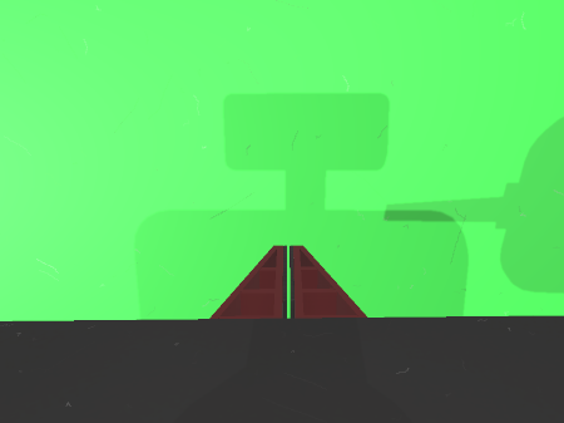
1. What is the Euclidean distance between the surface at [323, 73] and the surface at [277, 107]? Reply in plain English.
0.8 inches
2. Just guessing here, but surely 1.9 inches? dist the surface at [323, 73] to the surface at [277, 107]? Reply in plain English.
About 0.8 inches apart.
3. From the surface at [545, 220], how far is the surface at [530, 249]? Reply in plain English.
Somewhere around 0.5 inches.
